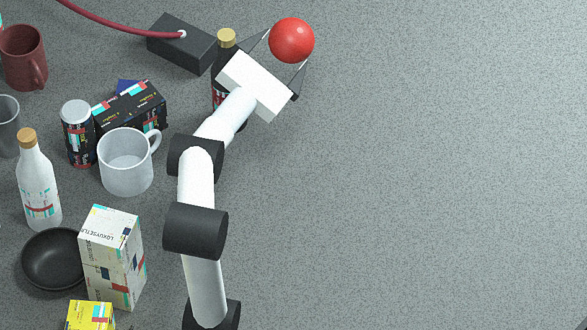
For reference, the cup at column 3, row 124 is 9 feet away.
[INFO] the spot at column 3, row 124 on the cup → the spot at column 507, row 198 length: 3 feet
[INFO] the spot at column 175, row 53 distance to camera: 10 feet
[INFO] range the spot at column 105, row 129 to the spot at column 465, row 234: 2 feet
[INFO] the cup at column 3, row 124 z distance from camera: 9 feet
